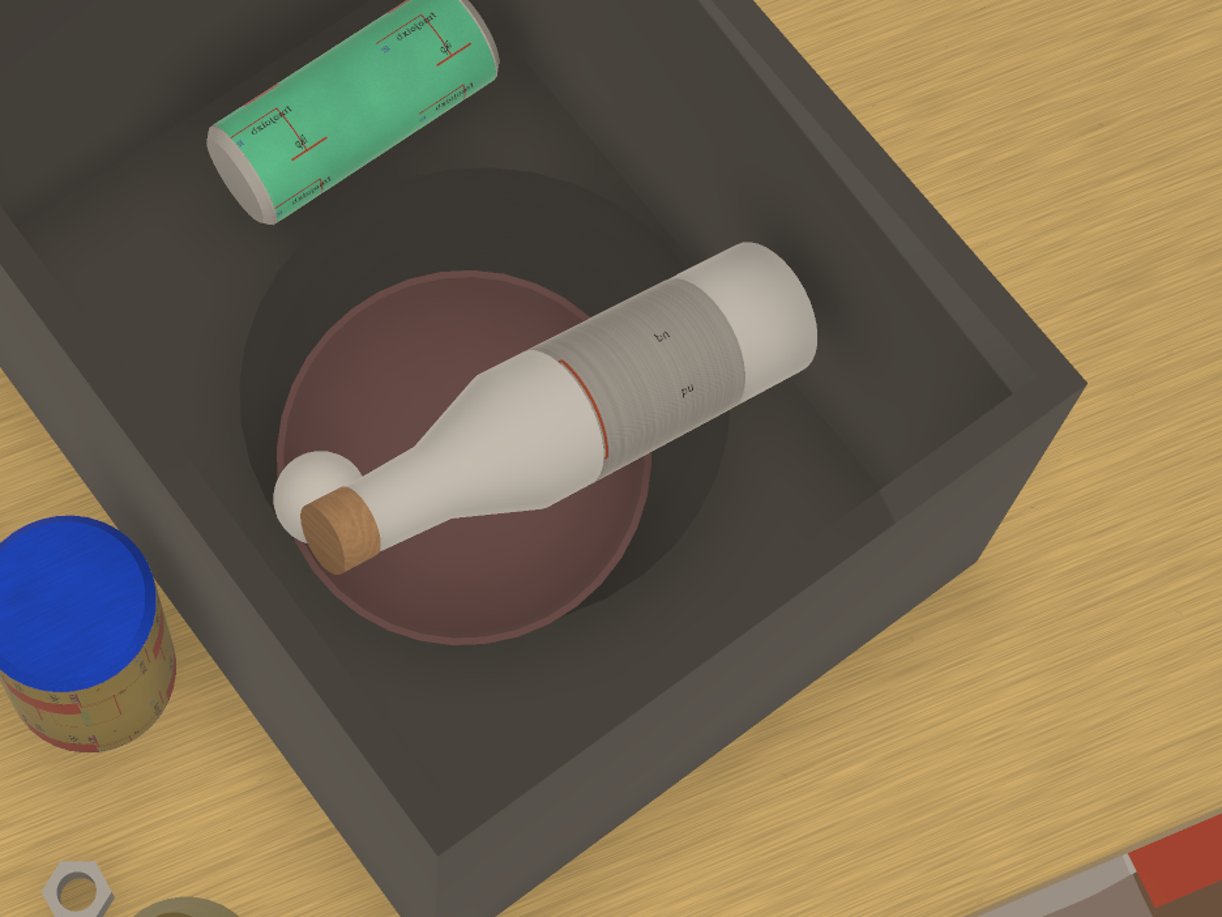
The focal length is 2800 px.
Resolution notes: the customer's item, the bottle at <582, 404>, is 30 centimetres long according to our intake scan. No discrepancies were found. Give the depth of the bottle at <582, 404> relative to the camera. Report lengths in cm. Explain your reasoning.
True size = 30.0 cm (given)
Edge pixels: (308, 545), (805, 291)
Size in the image = sqrt((805 - 308)^2 + (545 - 291)^2) = 558 px
Distance from the camera = focal length * true size / size in the image = 2800 * 30.0 / 558 = 150.5 cm
